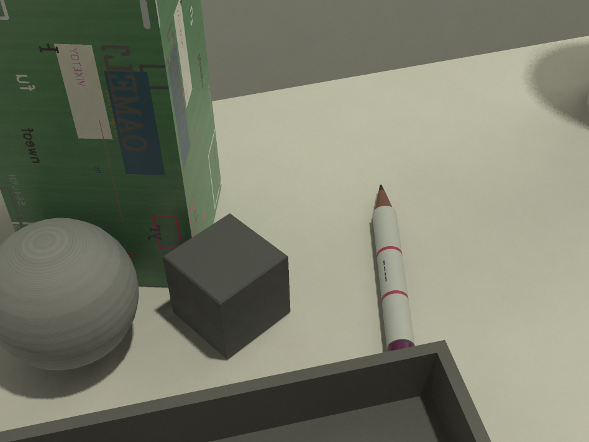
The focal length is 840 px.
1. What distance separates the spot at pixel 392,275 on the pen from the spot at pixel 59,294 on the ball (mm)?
About 132 millimetres apart.
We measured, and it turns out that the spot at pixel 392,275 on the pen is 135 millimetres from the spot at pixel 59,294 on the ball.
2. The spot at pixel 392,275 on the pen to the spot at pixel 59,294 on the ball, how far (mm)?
135 millimetres
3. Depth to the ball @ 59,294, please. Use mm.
It's 295 millimetres away.
